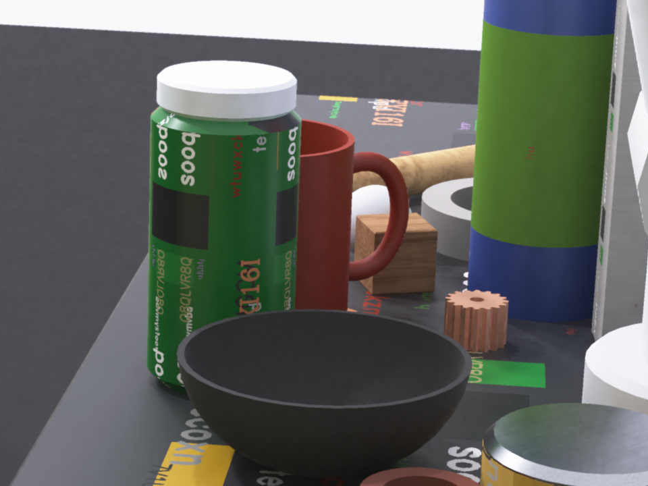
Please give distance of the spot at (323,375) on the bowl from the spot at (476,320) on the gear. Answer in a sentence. The direct distance between the spot at (323,375) on the bowl and the spot at (476,320) on the gear works out to 11.8 centimeters.
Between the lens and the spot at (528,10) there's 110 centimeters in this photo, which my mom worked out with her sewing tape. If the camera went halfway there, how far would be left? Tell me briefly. Going by the figure you gave, it's 55 centimeters.
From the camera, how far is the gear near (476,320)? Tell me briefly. The camera depth at the gear near (476,320) is 108.5 centimeters.
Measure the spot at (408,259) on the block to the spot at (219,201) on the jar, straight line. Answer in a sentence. Taking depth into account, the spot at (408,259) on the block and the spot at (219,201) on the jar are 21.9 centimeters apart.
